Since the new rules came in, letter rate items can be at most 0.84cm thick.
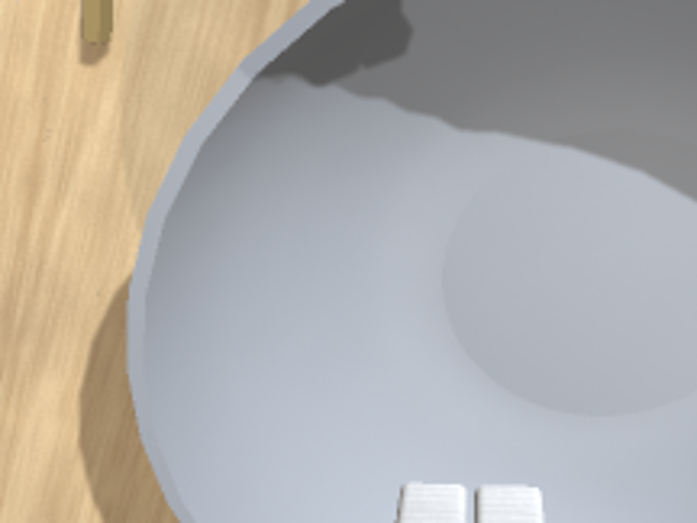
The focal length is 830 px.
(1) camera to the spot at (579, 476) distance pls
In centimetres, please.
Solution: 21.6
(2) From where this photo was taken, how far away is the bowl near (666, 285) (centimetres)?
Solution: 18.7
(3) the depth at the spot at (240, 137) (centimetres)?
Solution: 14.8
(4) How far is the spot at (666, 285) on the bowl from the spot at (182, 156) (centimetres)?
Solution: 11.4
